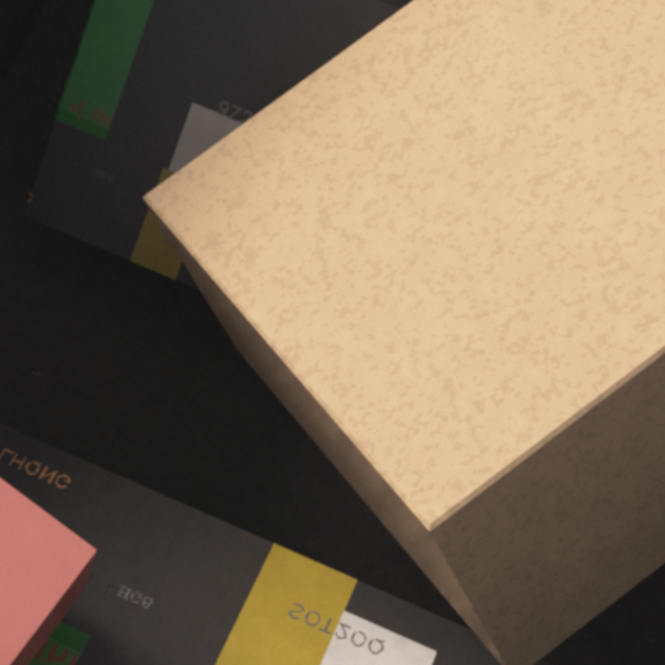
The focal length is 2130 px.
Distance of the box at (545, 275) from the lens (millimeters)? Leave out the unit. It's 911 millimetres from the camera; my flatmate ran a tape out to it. 911
